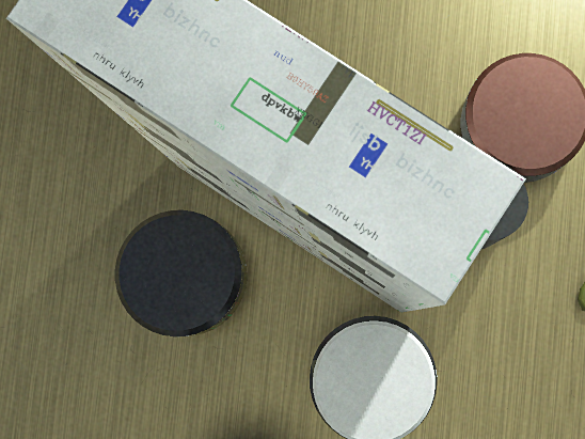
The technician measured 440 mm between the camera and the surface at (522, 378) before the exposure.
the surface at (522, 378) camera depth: 440 mm.
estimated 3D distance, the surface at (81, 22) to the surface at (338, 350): 177 mm.
